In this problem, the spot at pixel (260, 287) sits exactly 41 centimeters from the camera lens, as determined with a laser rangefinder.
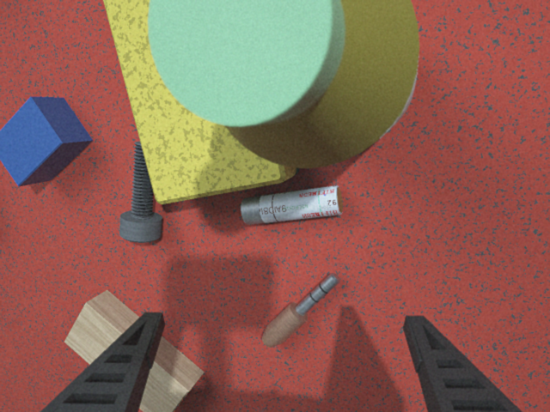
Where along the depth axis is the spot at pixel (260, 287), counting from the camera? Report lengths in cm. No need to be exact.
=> 41 centimeters.
